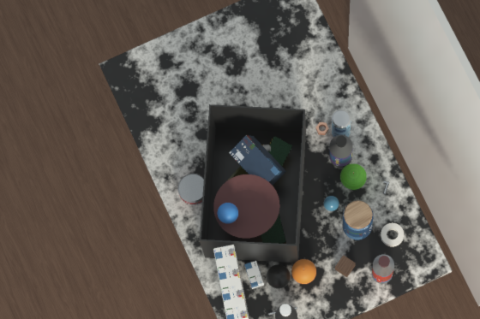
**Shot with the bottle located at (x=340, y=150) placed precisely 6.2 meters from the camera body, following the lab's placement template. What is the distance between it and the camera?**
6.2 meters

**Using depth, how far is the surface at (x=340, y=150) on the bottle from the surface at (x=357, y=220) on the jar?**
0.27 meters

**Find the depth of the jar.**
6.13 meters

